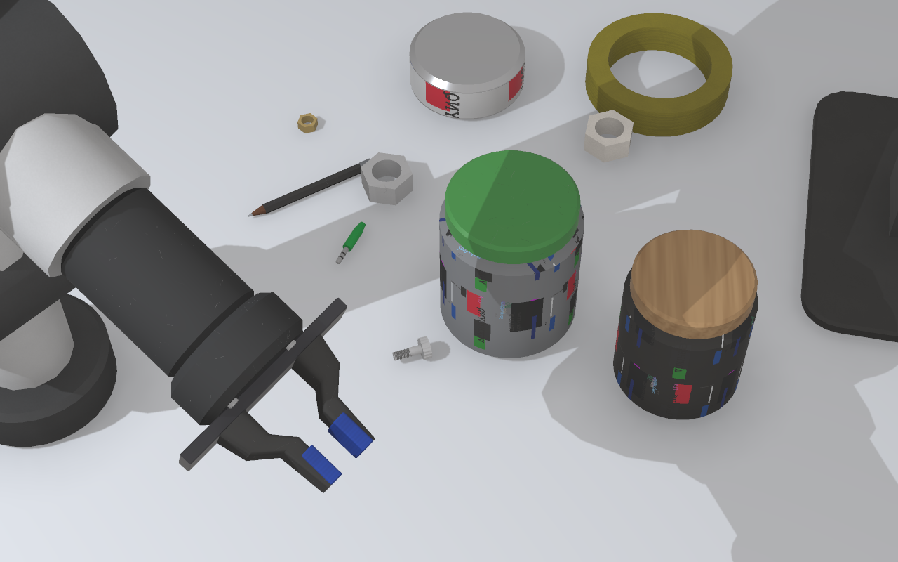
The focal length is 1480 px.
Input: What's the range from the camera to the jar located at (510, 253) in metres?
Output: Approx. 0.868 m
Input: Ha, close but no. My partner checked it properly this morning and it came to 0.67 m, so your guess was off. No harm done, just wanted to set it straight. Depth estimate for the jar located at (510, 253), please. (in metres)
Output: 0.67 m
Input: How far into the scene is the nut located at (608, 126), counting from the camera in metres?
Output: Approx. 0.825 m
